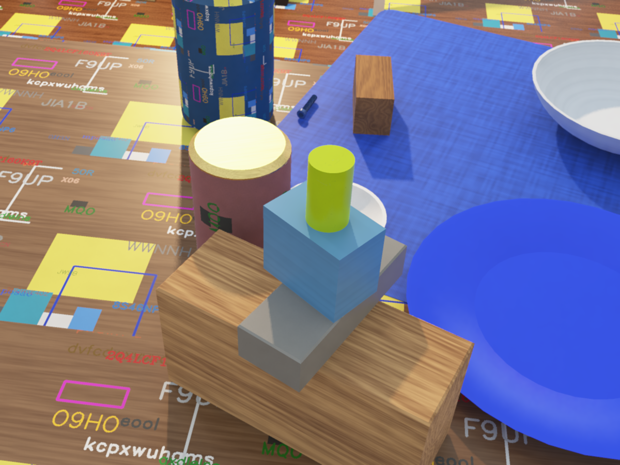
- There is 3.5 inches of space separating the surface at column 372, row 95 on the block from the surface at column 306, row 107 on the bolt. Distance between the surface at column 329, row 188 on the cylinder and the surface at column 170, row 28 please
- 104.6 inches
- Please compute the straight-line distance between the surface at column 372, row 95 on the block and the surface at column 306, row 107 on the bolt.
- 3.5 inches
